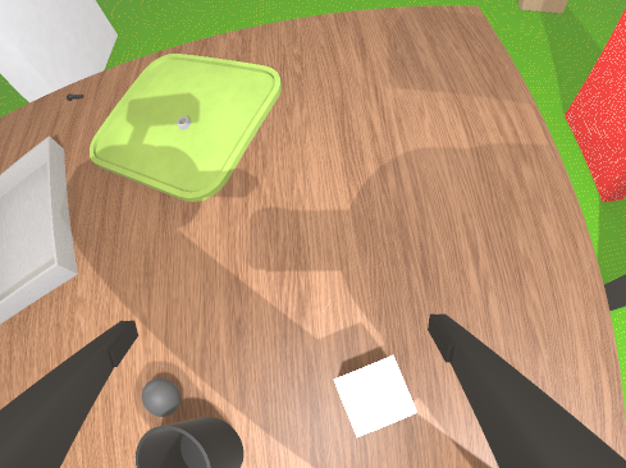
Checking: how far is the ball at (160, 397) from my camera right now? About 0.302 metres.
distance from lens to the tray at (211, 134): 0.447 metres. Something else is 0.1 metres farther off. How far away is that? It works out to 0.547 metres.
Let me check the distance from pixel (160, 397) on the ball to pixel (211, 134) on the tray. It comes to 0.315 metres.
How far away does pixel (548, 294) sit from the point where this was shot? 0.326 metres from the camera.
